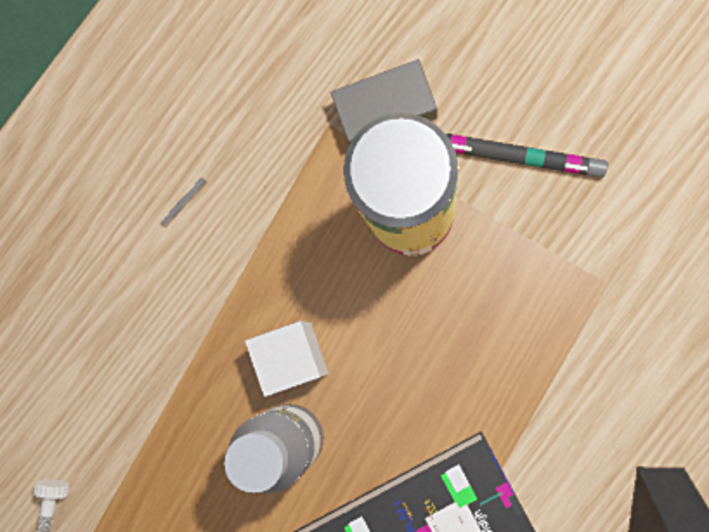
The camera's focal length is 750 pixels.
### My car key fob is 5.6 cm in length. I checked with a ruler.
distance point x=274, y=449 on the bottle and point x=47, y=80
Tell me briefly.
approx 29.4 cm

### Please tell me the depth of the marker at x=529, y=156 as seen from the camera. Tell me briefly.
Around 46.3 cm.

